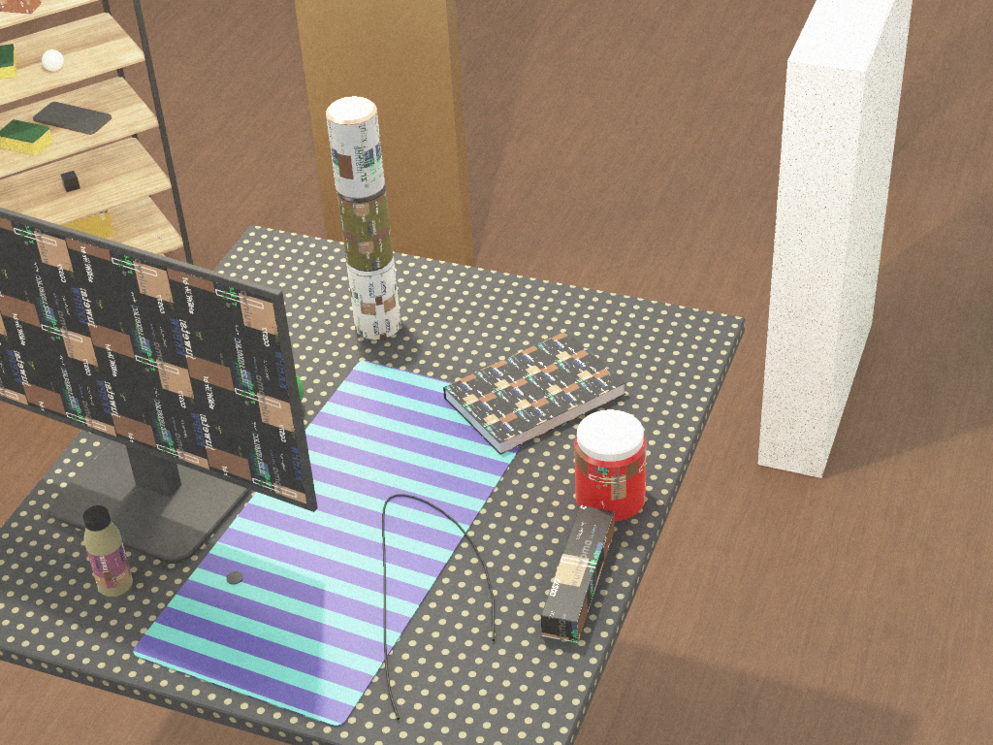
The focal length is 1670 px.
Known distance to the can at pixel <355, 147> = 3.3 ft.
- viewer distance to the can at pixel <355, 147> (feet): 3.3
